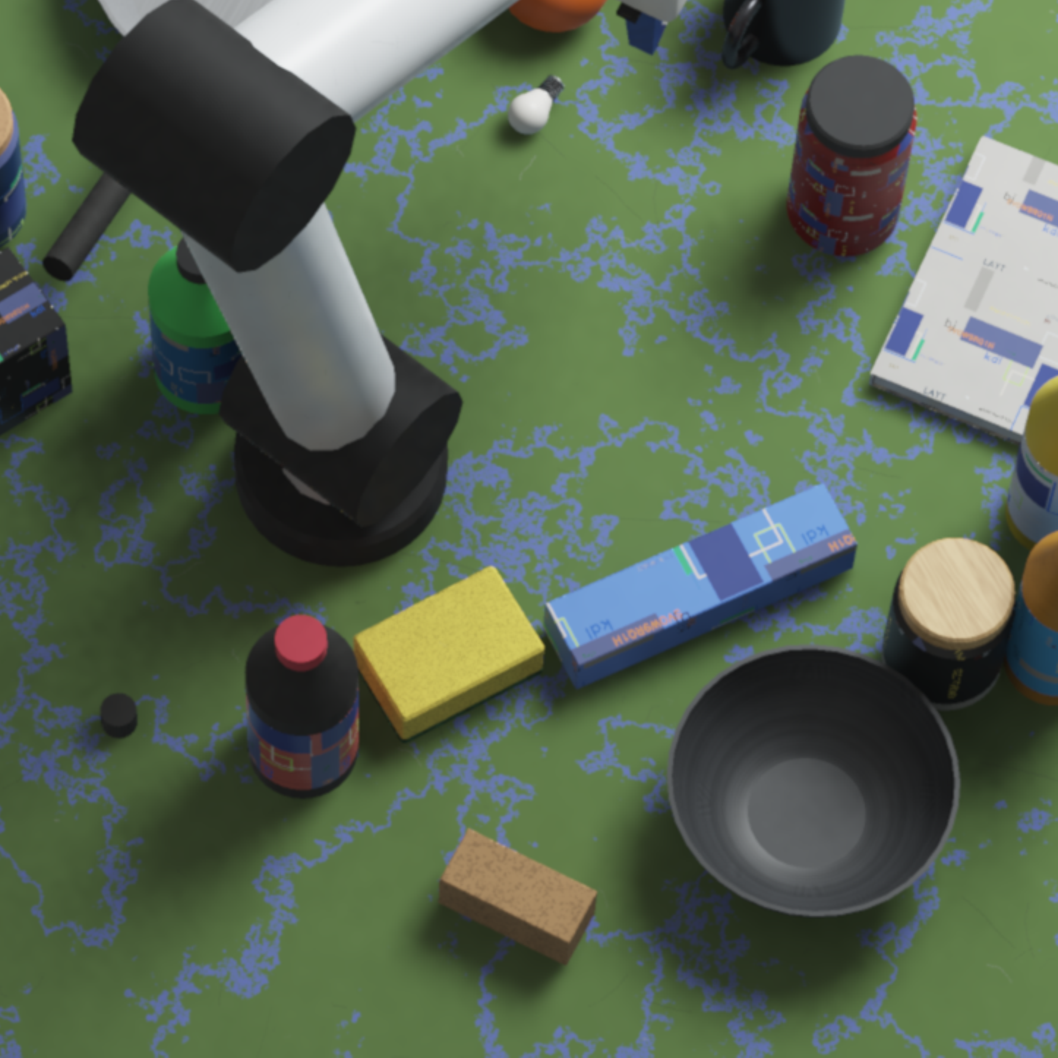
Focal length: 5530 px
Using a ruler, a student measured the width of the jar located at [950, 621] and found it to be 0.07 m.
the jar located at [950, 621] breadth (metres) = 0.07
